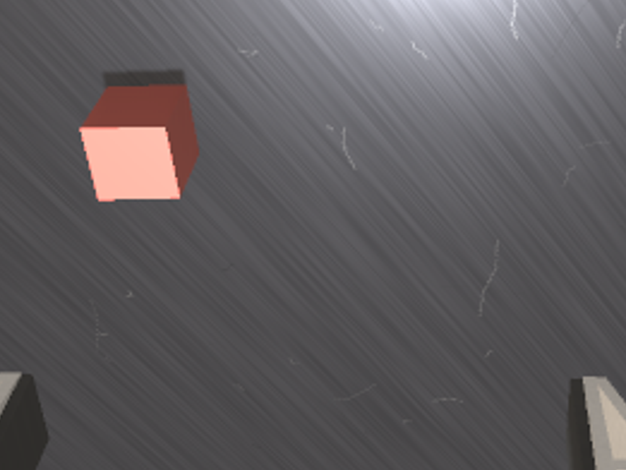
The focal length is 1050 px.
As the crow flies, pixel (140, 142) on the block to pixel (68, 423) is 4 in.
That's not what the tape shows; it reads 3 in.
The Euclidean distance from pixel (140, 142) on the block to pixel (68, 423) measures 3 in.
